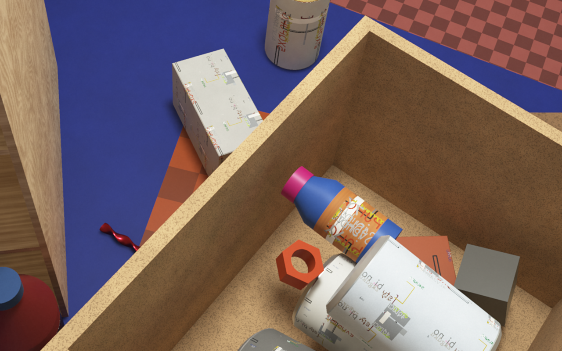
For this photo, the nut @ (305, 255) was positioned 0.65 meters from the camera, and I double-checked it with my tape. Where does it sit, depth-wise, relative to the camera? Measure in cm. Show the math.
Distance from the camera = 65.0 cm (your figure)
So the depth is 65.0 cm.
